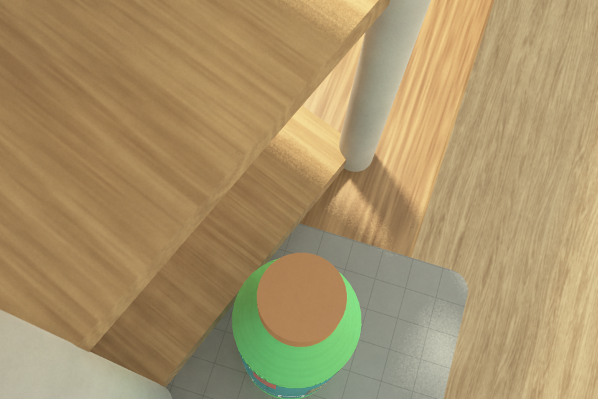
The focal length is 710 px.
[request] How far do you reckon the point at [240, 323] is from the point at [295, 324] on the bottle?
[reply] approx 44 millimeters
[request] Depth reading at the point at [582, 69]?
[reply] 1464 millimeters from the camera.
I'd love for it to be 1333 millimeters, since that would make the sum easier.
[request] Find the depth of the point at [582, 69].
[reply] Somewhere near 1464 millimeters.
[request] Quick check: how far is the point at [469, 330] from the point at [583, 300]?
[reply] Somewhere around 225 millimeters.
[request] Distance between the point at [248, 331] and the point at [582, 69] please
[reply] The distance is about 1382 millimeters.
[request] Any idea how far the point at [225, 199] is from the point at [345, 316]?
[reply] Roughly 151 millimeters in a straight line.
